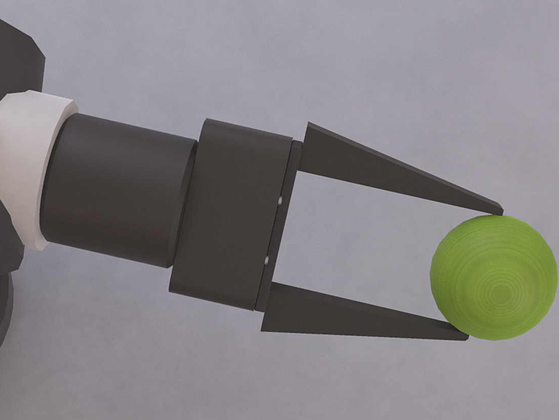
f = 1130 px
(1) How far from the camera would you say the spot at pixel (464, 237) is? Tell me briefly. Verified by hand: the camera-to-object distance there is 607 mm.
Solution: 607 mm from the camera.
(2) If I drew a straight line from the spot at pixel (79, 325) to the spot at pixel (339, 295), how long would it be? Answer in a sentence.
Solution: It comes to 175 mm.
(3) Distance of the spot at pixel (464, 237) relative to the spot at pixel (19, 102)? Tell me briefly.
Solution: Straight line: 249 mm.
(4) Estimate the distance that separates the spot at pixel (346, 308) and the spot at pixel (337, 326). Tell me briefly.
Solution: Straight line: 11 mm.
